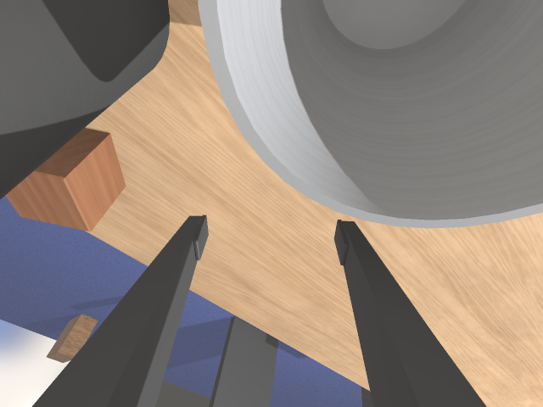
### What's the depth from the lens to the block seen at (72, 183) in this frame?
5.9 in.

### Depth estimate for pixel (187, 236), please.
3.5 in.

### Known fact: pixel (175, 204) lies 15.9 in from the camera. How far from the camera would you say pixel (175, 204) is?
15.9 in.

